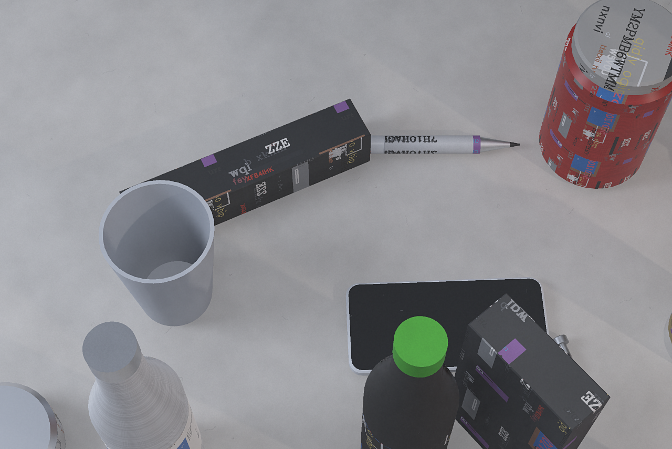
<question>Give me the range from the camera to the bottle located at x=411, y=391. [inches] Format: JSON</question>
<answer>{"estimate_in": 26}</answer>
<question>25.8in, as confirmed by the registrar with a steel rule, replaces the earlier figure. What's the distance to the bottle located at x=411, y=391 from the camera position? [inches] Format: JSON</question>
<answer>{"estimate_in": 25.8}</answer>
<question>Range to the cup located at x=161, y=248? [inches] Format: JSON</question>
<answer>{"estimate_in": 34.7}</answer>
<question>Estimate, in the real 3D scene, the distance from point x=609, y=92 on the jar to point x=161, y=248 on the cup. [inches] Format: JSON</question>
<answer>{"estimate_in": 14}</answer>
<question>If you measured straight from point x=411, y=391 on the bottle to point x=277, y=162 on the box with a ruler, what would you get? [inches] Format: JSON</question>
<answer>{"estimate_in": 11.6}</answer>
